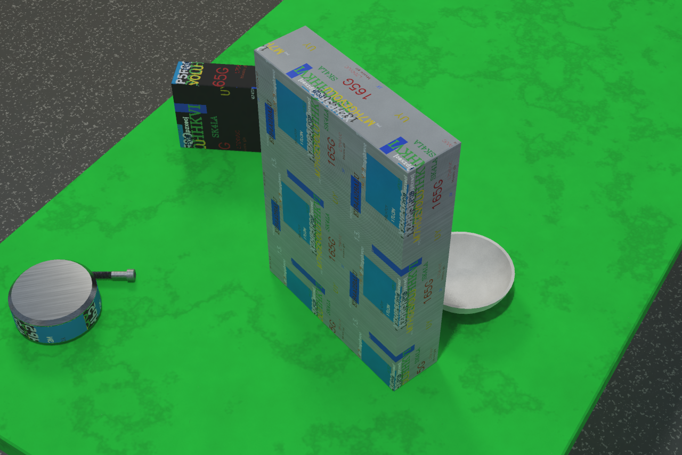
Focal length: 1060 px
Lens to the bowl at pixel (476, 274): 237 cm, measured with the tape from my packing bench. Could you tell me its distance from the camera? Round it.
237 cm.

